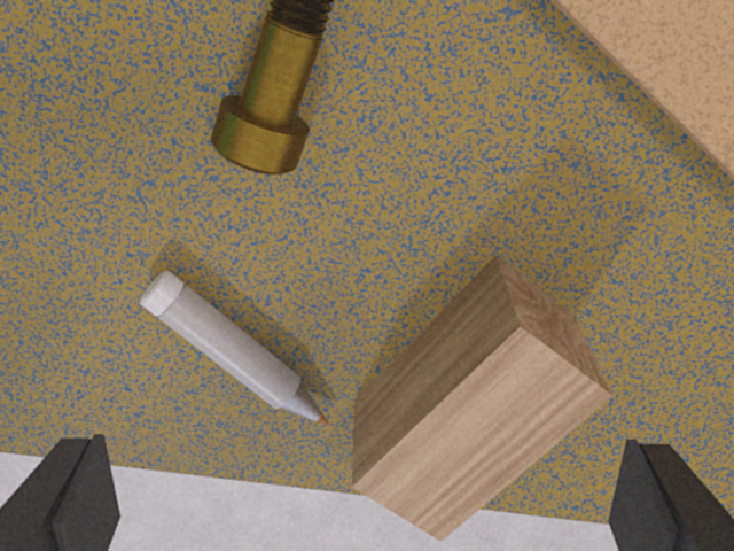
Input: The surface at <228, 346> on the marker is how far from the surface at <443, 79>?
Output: 12.9 cm
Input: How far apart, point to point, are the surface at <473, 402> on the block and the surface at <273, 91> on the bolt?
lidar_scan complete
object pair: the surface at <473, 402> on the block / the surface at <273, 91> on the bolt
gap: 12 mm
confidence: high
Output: I think there's been a mix-up: it looks like 12.4 cm, not 12 mm.
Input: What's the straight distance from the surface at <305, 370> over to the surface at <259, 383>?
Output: 2.4 cm
